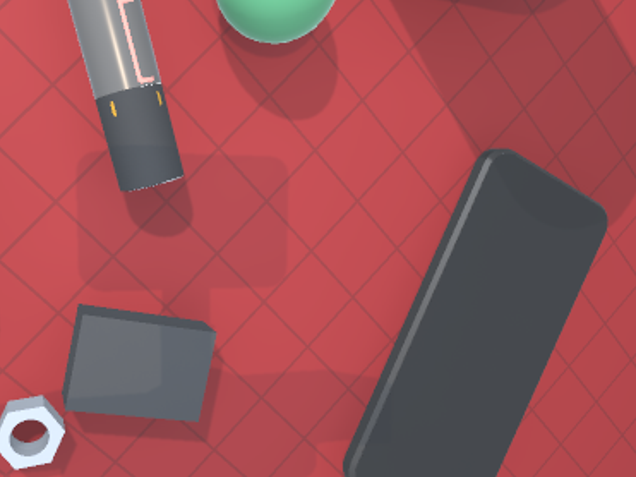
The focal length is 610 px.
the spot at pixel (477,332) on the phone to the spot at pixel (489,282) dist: 0.8 inches
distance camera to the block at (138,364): 7.3 inches
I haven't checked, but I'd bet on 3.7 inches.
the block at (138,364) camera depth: 7.3 inches
